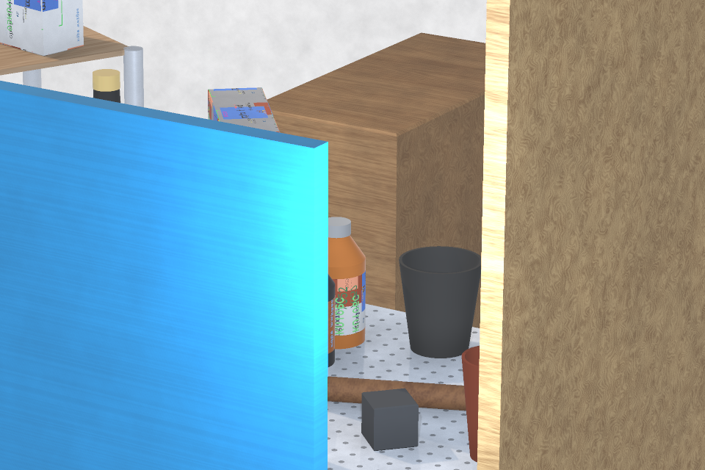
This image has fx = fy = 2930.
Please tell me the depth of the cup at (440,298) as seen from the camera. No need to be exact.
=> about 299 cm
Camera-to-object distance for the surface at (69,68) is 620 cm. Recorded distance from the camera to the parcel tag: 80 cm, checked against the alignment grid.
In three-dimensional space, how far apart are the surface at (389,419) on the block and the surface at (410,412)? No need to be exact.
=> about 2 cm
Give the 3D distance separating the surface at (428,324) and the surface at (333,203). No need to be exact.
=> about 139 cm
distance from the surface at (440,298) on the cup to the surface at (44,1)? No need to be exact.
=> about 52 cm
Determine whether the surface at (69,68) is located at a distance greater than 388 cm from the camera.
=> yes
